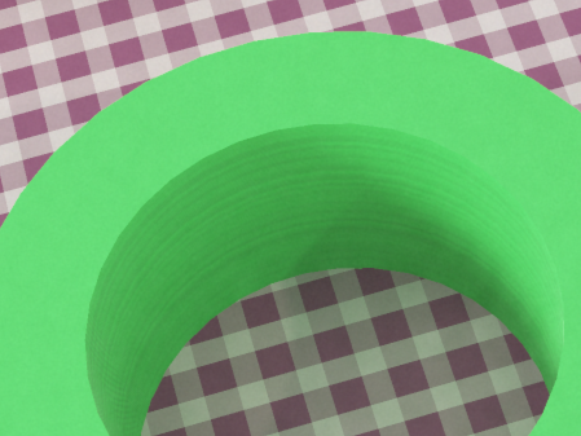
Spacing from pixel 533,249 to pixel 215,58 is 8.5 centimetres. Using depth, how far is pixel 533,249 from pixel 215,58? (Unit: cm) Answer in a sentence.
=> The distance from pixel 533,249 to pixel 215,58 is 8.5 centimetres.
